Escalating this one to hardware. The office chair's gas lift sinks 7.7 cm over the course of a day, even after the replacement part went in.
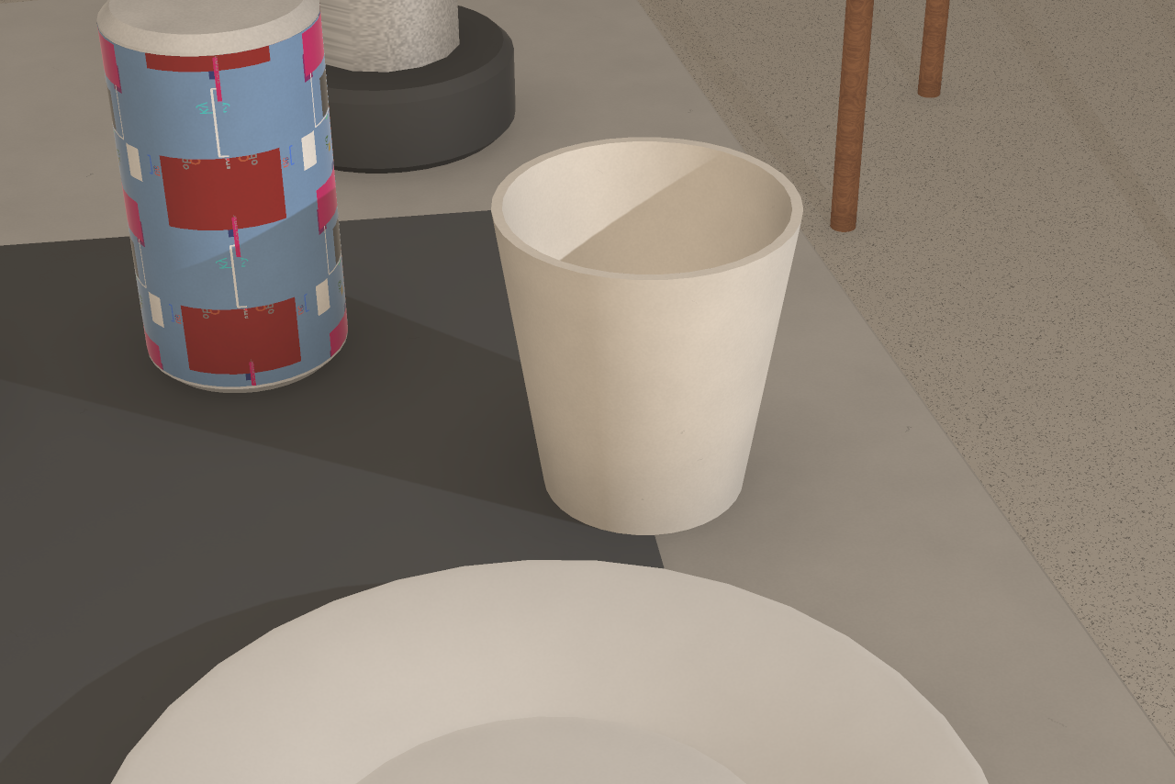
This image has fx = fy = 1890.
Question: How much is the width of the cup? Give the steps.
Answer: Distance ≈ 52.0 cm
Opposite edges: (521, 358), (781, 307)
Span in the image = √((781 - 521)² + (358 - 307)²) = 265 px
Actual span = distance · span in the image / focal length = 52.0 · 265 / 1890 = 7.3 cm
